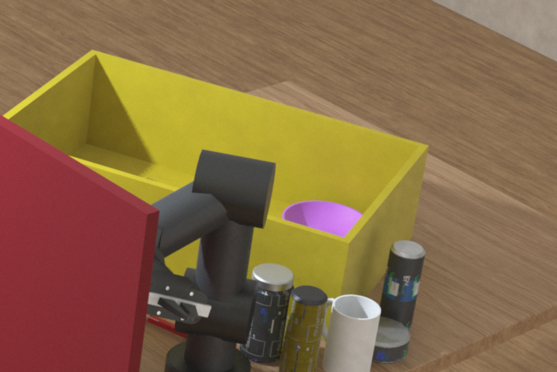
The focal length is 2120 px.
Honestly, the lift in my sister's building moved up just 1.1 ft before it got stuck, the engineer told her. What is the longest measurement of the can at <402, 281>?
0.4 ft
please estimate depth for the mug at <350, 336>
9.9 ft
